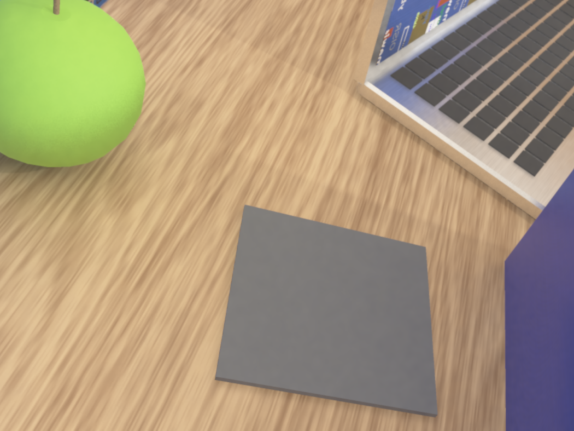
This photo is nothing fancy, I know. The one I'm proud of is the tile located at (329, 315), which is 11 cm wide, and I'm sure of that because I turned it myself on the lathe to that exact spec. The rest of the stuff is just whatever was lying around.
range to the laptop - 58 cm.
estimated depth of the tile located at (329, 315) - 37.7 cm.
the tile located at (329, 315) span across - 11 cm.
